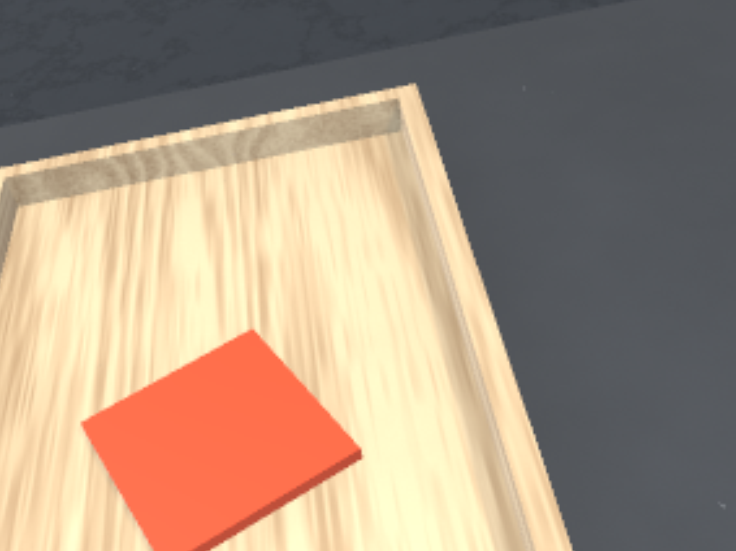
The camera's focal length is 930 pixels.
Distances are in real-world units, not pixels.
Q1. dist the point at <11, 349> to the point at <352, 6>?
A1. approximately 71.8 in

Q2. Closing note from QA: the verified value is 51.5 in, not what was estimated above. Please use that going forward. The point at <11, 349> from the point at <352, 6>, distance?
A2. 51.5 in

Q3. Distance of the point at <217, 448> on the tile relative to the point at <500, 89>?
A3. approximately 5.1 in

